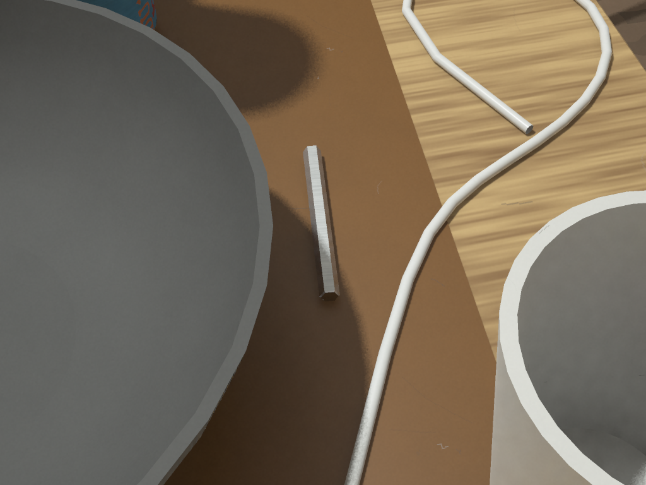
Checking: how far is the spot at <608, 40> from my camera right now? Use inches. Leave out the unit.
11.8
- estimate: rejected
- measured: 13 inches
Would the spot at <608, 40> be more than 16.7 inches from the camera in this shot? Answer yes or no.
no
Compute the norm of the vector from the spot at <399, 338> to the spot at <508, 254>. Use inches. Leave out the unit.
1.9
